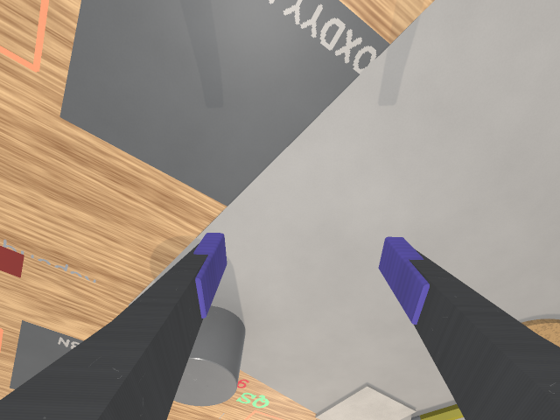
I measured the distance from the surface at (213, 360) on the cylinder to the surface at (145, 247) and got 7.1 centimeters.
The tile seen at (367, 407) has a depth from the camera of 19.1 centimeters.
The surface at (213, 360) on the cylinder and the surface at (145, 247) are 7.1 centimeters apart.
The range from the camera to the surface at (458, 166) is 10.5 centimeters.
